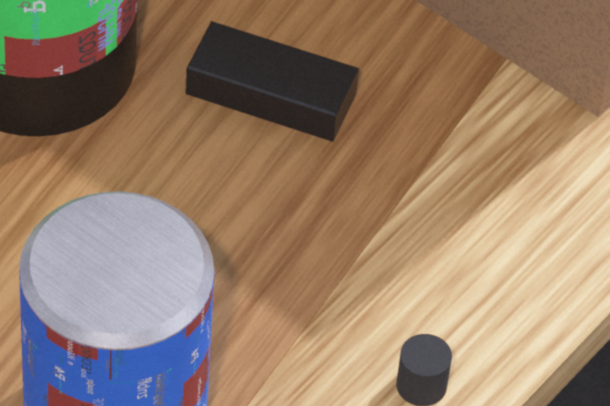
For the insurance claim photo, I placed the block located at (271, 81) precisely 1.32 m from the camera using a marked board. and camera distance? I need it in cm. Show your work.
Distance from the camera = 132.0 cm, as given
There's nothing to calculate: the depth is 132.0 cm.
